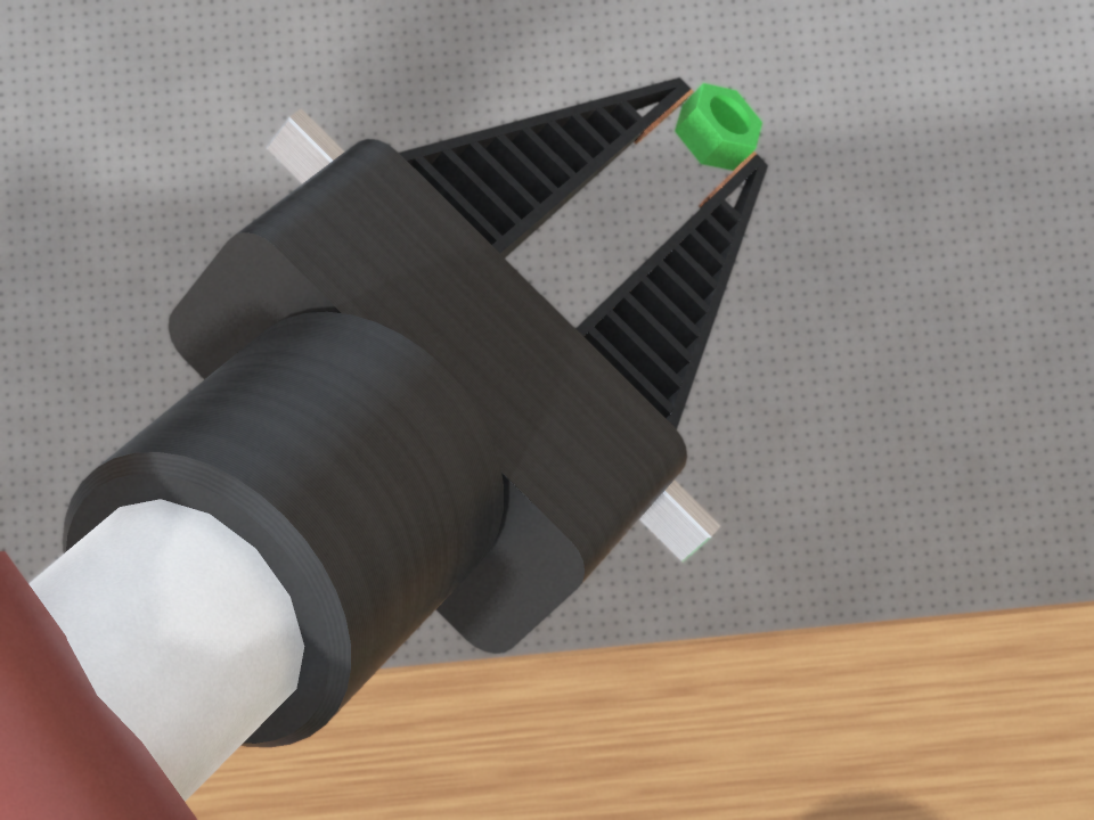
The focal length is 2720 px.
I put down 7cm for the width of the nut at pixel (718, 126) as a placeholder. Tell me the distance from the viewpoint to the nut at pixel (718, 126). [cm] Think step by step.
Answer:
True span ≈ 2.1 cm
Edge pixels: (691, 97), (746, 157)
Apparent span = √((746 − 691)² + (157 − 97)²) = 81 px
Depth = focal length × true span / apparent span = 2720 × 2.1 / 81 = 70.5 cm
